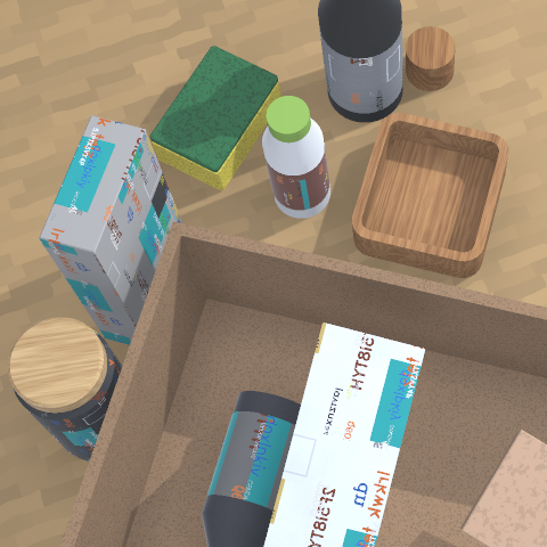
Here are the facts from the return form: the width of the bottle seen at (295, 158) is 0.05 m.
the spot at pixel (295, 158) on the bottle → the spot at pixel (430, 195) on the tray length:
0.161 m
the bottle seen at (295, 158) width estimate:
0.05 m
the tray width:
0.123 m
